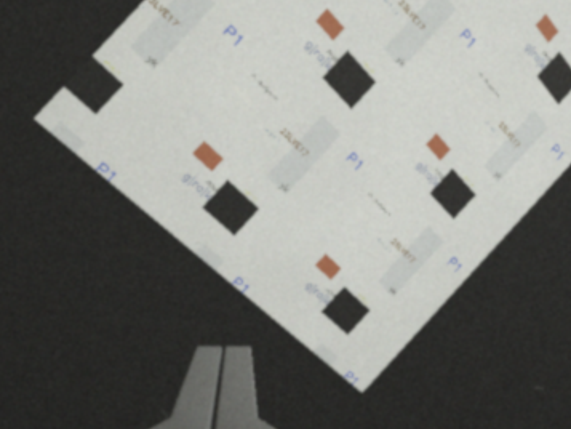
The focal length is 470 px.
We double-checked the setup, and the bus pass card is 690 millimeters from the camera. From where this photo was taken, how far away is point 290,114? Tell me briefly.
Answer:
That's 217 millimeters.
